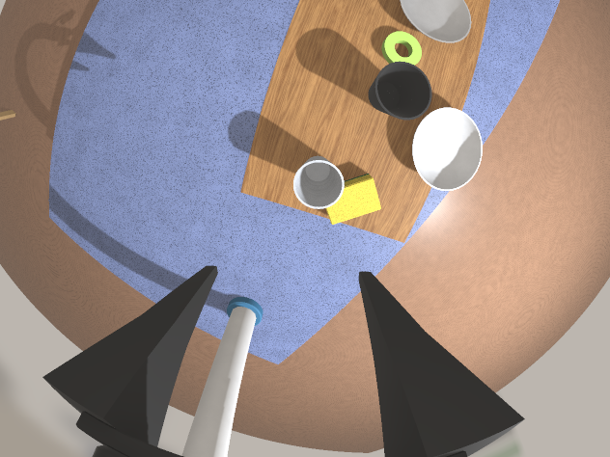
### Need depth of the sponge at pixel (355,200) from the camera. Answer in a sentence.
The depth is 15.9in.

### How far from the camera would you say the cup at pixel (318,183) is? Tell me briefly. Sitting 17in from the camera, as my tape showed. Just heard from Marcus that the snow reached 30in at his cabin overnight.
17in, going by the figure you gave.

